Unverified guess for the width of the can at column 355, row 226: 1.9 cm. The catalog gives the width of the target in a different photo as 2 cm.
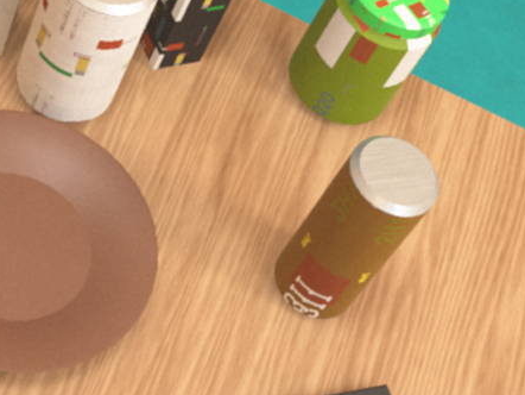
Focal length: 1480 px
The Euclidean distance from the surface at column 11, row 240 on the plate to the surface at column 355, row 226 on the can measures 20.5 cm.
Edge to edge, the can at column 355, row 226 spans 5.1 cm.
